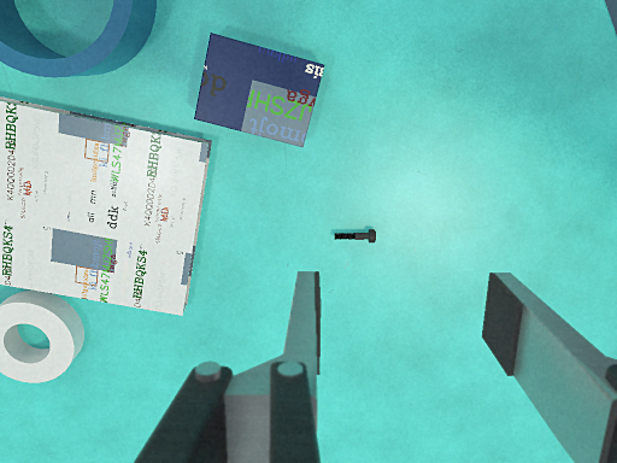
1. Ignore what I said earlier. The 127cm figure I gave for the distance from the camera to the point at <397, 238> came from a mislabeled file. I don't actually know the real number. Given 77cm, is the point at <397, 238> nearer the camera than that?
yep
